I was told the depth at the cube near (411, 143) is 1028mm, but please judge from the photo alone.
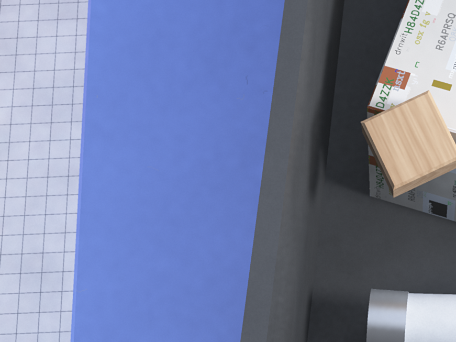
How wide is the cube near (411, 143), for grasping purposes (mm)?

33mm

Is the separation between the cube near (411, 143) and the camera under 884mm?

yes

